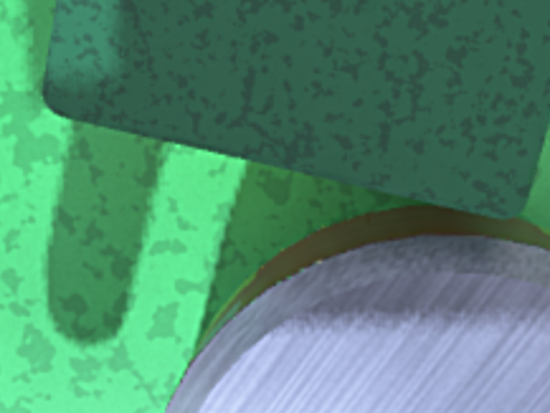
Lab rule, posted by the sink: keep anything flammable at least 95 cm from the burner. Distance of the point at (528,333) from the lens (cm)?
roughly 12.8 centimeters
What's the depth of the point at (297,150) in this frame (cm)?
roughly 12.5 centimeters
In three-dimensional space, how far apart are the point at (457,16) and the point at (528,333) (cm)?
roughly 4.1 centimeters
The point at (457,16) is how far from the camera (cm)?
roughly 12.2 centimeters
